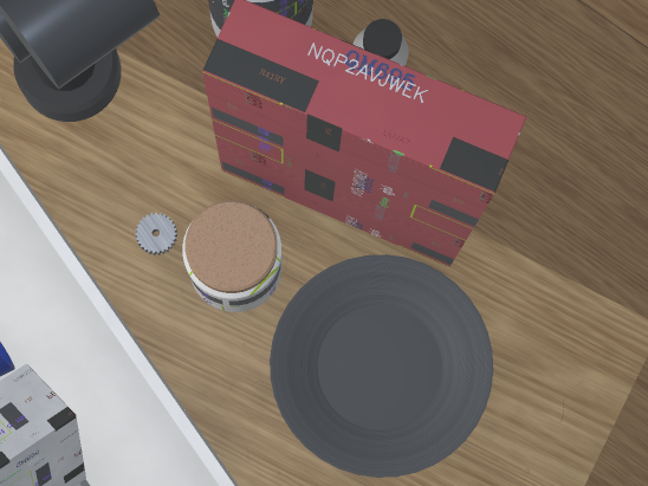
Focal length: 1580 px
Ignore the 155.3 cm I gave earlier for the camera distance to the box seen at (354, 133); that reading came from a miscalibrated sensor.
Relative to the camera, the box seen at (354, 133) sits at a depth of 103.2 cm.
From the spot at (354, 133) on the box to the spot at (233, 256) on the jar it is 21.6 cm.
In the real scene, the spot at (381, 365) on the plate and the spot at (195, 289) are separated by 16.6 cm, point to point.
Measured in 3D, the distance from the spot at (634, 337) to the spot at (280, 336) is 29.4 cm.
